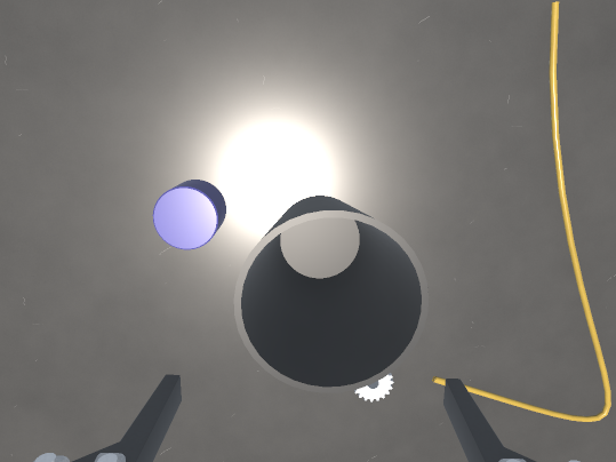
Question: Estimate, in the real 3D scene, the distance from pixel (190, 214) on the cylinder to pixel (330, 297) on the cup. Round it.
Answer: Estimated: 4 inches.

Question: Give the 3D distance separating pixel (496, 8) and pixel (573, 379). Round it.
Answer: 10 inches

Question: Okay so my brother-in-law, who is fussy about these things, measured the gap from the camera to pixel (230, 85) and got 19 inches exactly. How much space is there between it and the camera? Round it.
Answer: It's 19 inches away.

